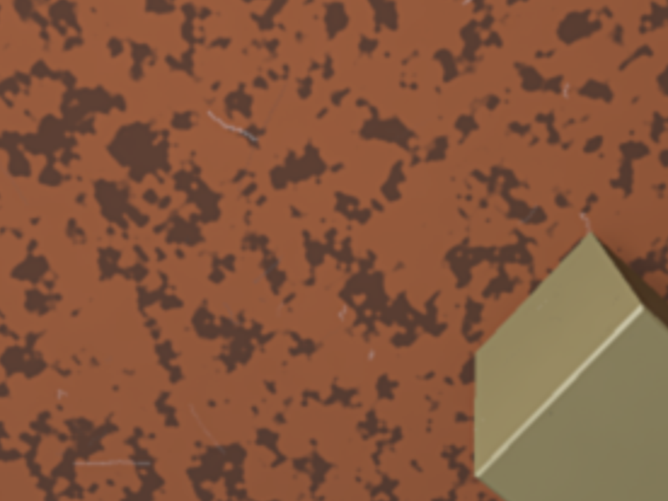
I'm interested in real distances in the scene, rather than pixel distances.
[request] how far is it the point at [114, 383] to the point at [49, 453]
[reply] 3.5 centimetres
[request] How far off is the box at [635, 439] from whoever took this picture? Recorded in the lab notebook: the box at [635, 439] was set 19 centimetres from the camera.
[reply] 19 centimetres
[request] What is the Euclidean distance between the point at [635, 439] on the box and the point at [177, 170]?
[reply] 16.6 centimetres
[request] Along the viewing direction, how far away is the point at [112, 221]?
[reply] 29.8 centimetres
